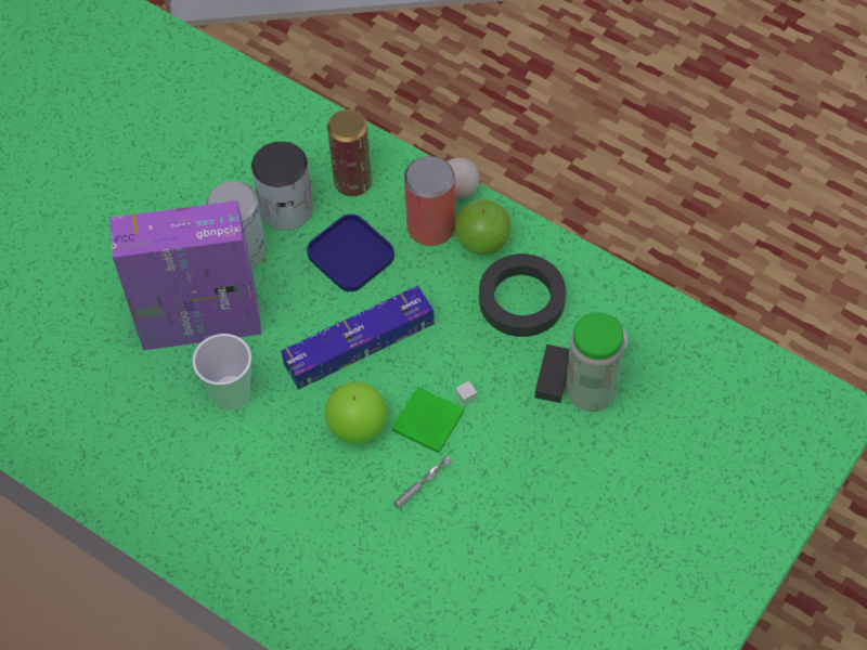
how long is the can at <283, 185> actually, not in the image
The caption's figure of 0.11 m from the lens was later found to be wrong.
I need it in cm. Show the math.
Distance ≈ 232.3 cm
Edge pixels: (275, 142), (290, 229)
Apparent size = √((290 − 275)² + (229 − 142)²) = 88 px
Focal length ≈ 1750 px
True size = distance × apparent size / focal length = 232.3 × 88 / 1750 = 11.7 cm
